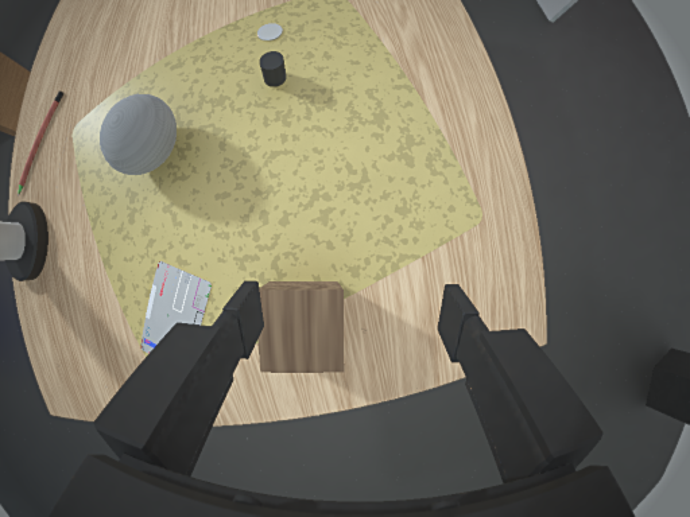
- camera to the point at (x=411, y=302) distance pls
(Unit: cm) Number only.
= 23.2
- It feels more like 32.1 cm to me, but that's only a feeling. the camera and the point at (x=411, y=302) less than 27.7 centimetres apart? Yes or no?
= yes
